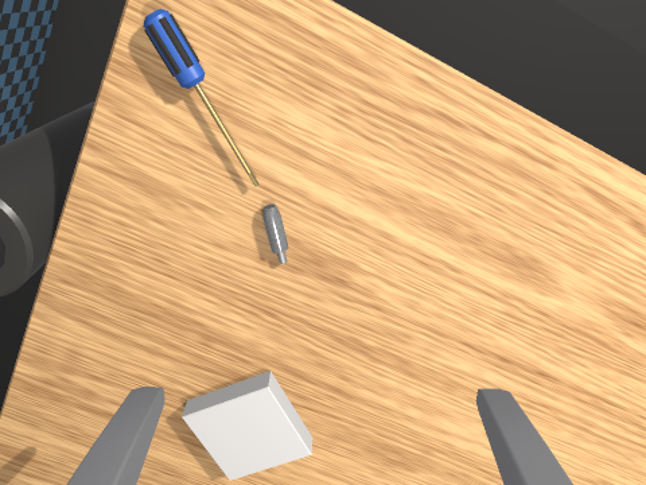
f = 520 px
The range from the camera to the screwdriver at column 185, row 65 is 296mm.
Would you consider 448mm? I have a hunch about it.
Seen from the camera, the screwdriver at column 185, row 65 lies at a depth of 296mm.
